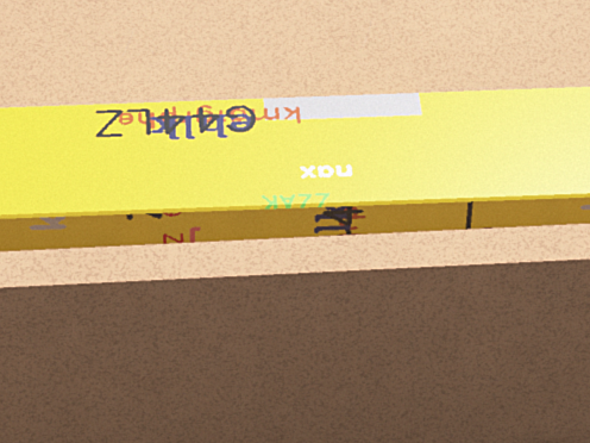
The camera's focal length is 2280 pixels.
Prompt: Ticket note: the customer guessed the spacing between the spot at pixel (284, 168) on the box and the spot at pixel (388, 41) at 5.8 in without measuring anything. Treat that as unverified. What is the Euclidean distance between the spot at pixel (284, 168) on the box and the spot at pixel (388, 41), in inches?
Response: 4.4

